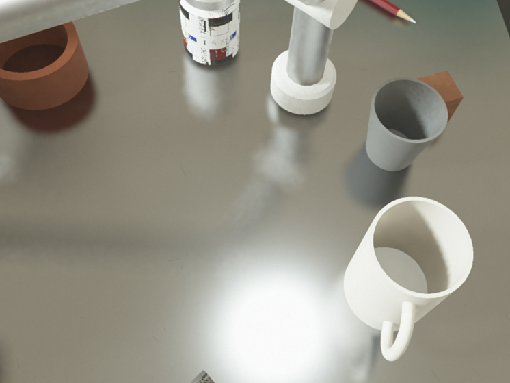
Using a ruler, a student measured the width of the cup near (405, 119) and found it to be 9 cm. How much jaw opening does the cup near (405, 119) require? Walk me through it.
Actual size ≈ 9.0 cm (your figure)
There's nothing to calculate: the width is 9.0 cm.
